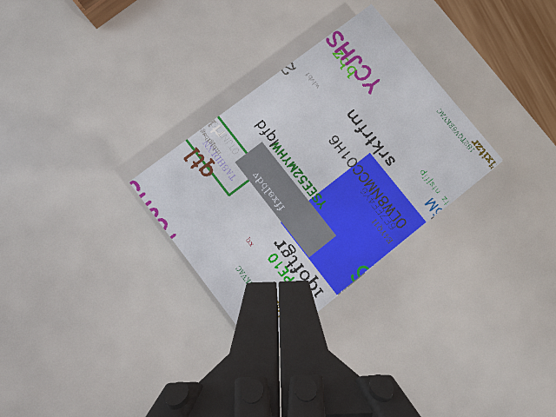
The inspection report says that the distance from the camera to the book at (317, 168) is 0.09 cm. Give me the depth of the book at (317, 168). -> Roughly 18 cm. The 0.09 cm figure must have the wrong number or unit.
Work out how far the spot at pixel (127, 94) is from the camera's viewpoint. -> 19.7 cm.
